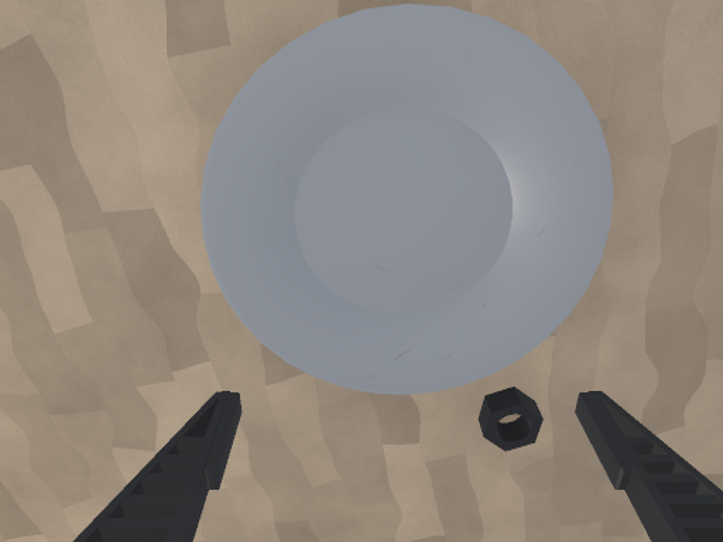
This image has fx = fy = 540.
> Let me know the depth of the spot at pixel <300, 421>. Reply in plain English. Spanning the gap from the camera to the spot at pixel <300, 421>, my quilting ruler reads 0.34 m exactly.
That's 0.34 m.
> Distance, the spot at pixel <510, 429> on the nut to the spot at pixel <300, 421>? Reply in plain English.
It comes to 0.13 m.
